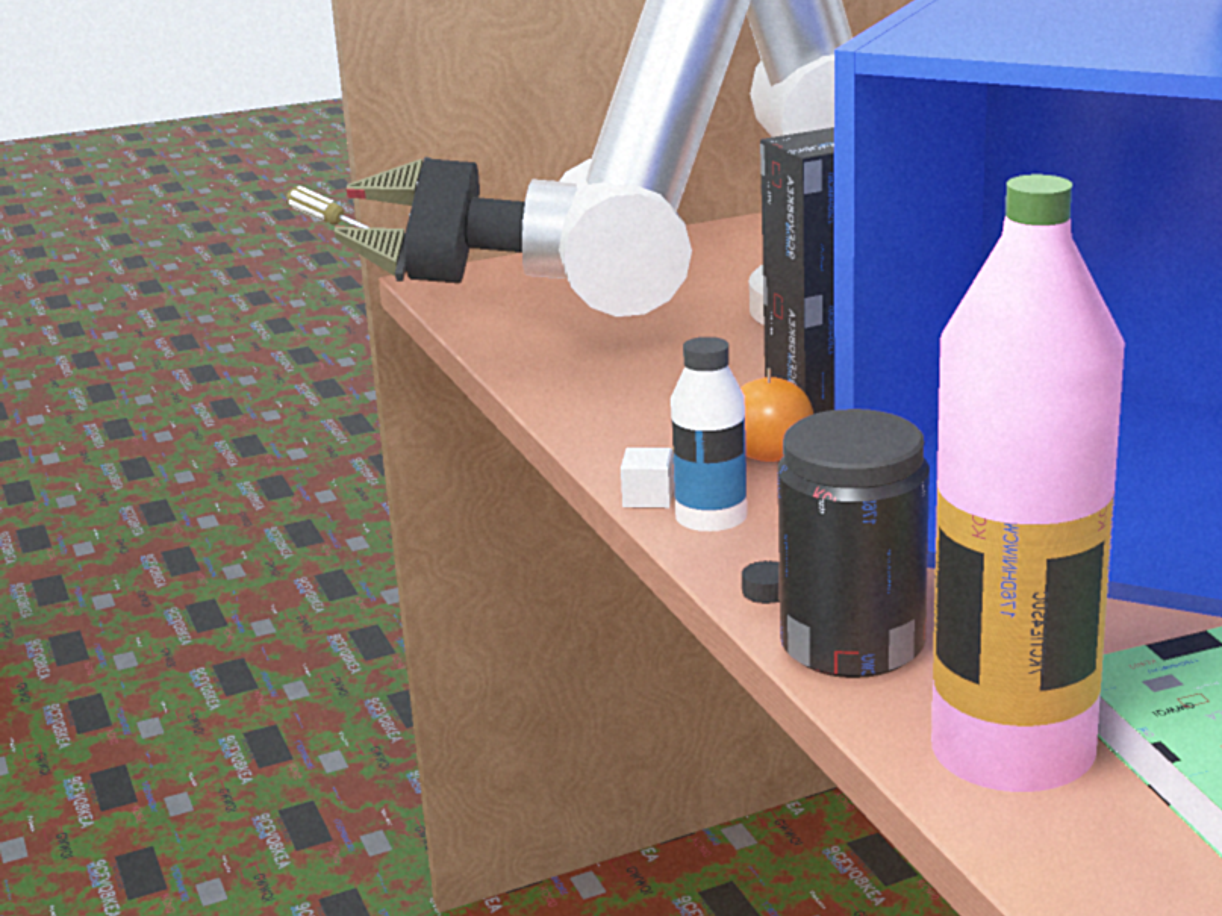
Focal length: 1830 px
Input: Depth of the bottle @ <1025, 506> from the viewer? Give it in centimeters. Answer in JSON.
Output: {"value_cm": 87.9}
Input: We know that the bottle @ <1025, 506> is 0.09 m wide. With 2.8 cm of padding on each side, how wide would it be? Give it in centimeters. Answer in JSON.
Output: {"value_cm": 14.6}
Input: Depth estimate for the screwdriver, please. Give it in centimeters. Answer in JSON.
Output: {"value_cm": 153.8}
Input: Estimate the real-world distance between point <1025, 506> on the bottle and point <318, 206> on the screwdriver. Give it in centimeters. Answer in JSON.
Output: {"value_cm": 82.4}
